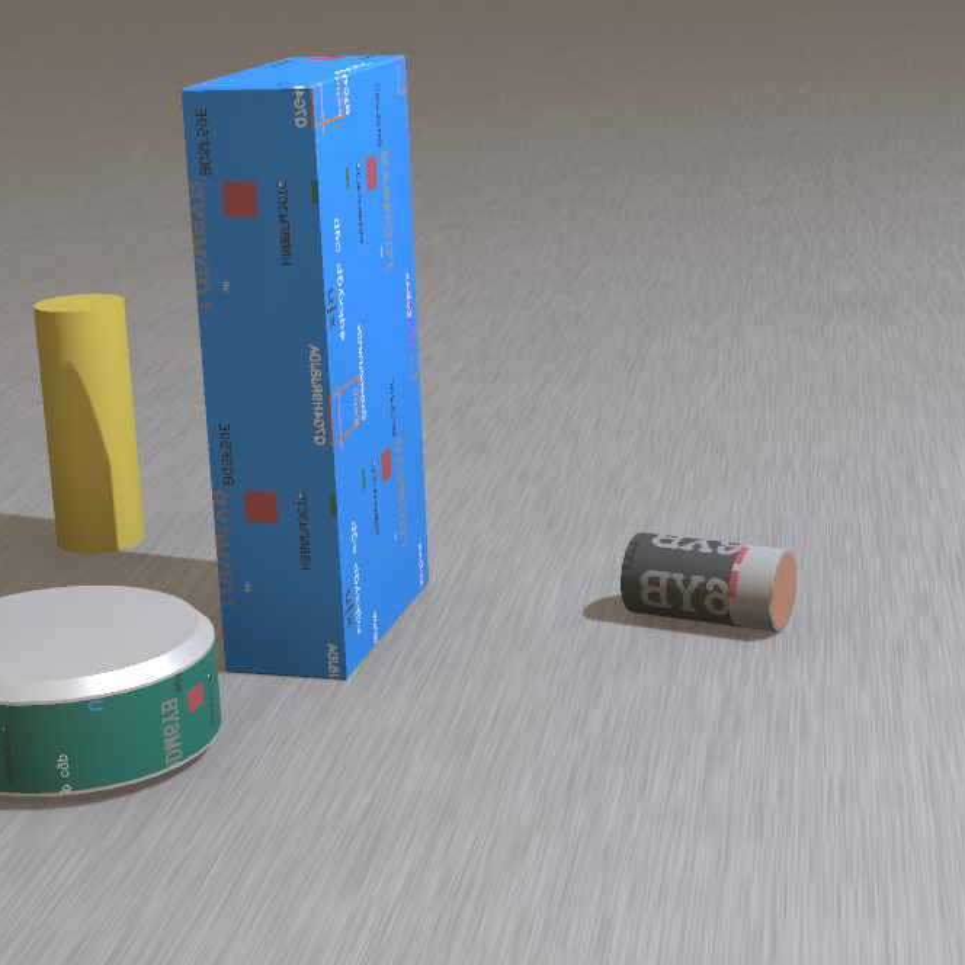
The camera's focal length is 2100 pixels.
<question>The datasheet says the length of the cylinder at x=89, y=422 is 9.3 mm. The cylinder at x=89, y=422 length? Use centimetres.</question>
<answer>It looks closer to 9.3 cm, so I'd double-check that 9.3 mm.</answer>
